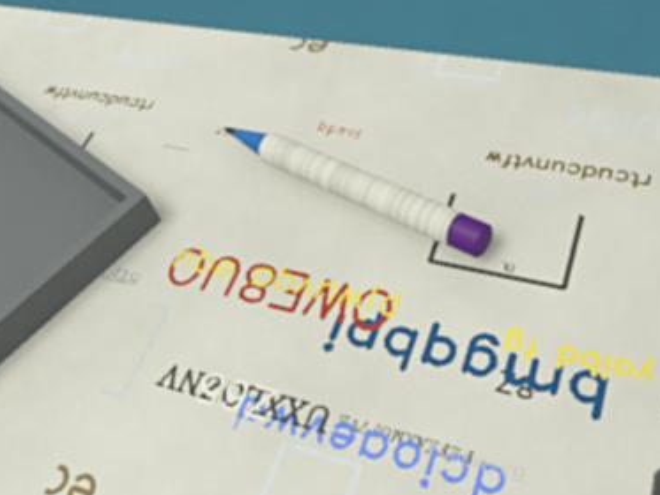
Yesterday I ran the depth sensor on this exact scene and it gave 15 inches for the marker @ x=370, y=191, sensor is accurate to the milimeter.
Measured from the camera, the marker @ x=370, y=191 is 15 inches away.
